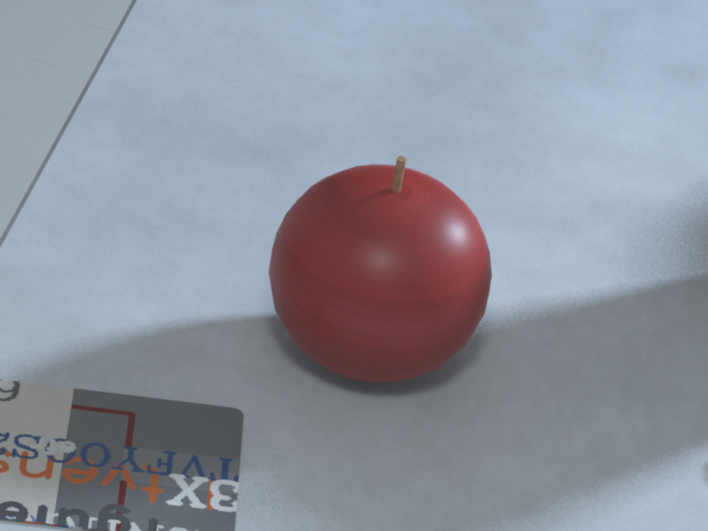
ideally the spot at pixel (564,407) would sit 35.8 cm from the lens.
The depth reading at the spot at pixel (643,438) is 74.2 cm.
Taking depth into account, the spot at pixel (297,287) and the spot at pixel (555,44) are 21.6 cm apart.
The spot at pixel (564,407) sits 74.7 cm from the camera.
